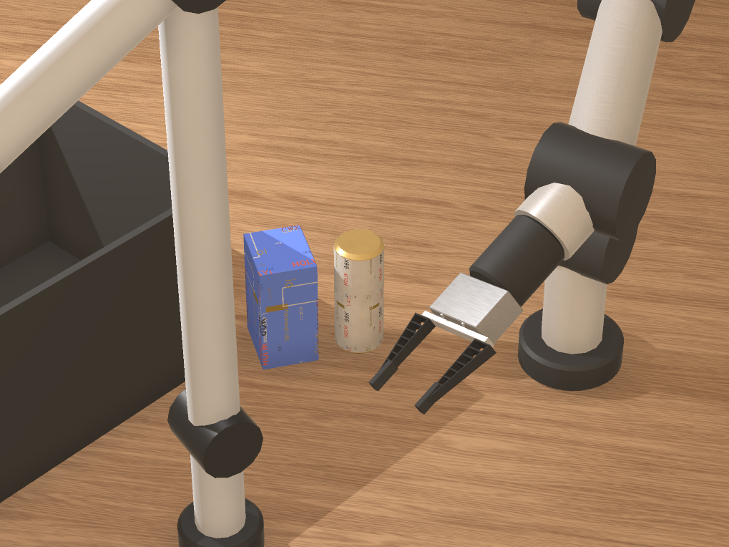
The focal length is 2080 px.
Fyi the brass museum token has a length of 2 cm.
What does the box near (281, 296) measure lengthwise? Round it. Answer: 15 cm
